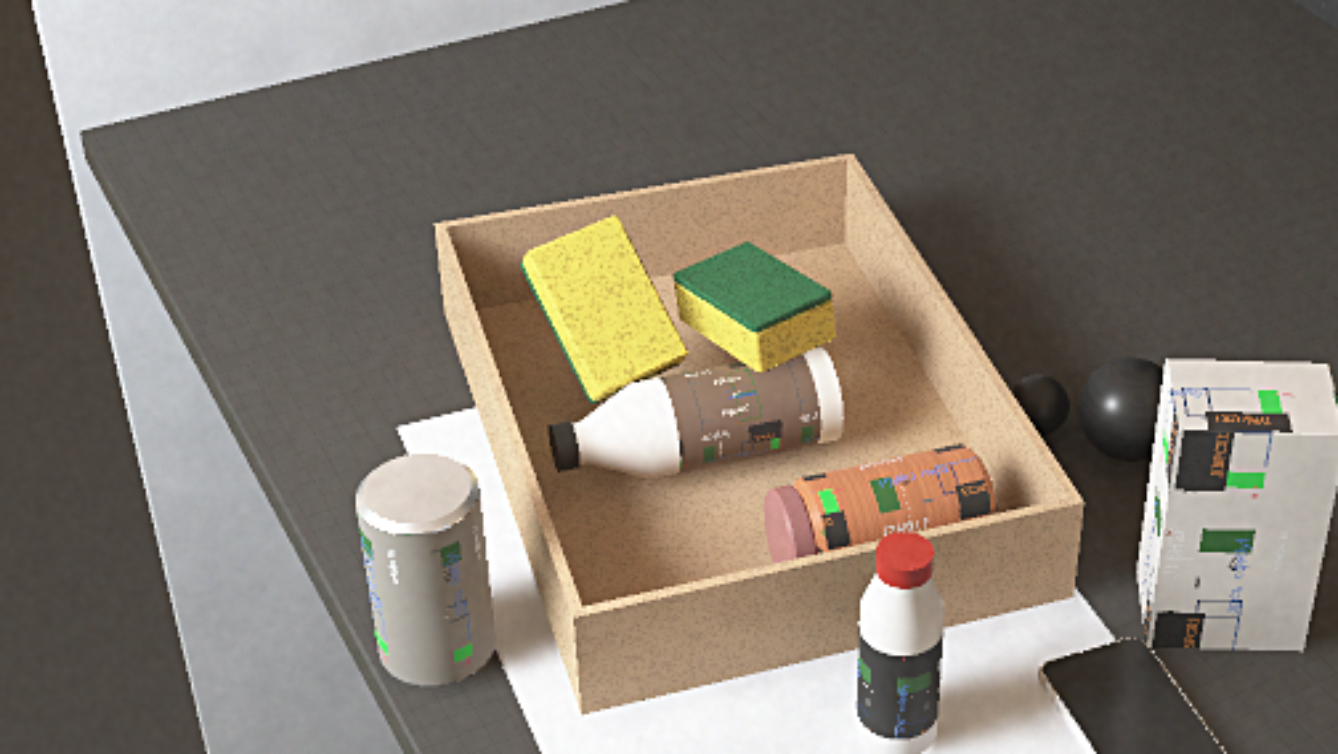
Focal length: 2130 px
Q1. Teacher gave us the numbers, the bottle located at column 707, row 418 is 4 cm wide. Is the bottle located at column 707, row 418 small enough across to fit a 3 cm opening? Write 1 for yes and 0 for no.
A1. 0

